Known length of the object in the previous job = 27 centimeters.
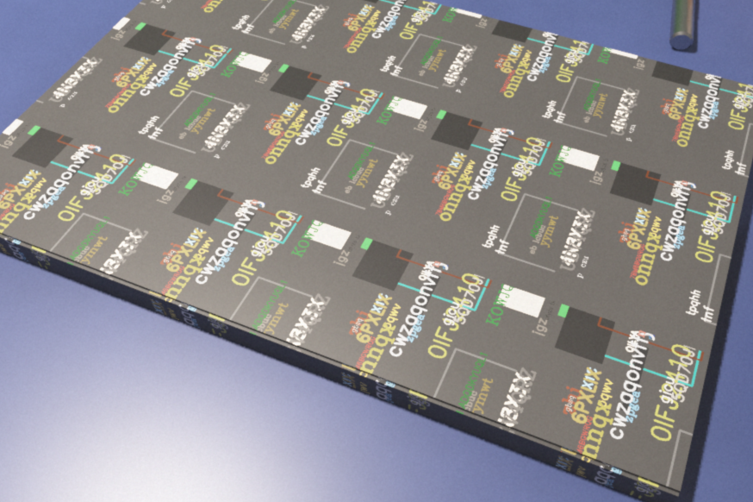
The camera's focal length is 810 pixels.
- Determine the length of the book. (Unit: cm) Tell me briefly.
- The longest visible dimension of the book is 23.2cm.
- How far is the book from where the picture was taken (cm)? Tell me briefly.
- The range from the camera to the book is 25.2cm.
